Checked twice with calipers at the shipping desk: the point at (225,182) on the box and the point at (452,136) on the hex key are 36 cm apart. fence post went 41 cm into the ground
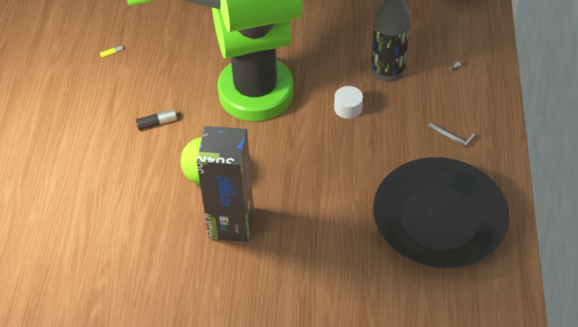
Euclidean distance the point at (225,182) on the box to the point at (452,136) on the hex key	36 cm.
